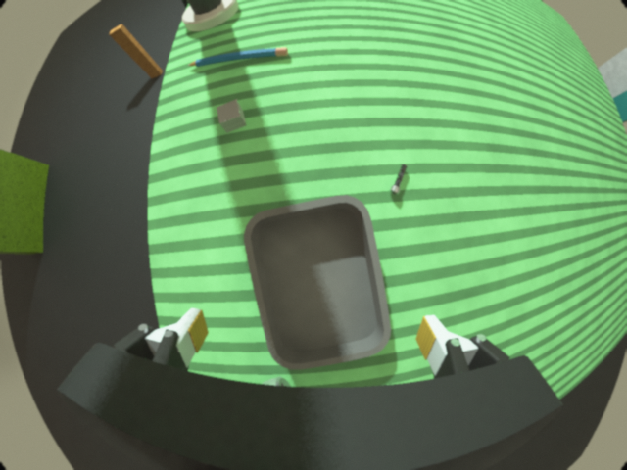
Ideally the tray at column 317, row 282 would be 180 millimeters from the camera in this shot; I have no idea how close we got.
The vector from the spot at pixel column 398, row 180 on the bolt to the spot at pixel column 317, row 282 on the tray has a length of 121 millimeters.
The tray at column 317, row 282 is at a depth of 214 millimeters.
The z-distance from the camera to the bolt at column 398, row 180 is 213 millimeters.
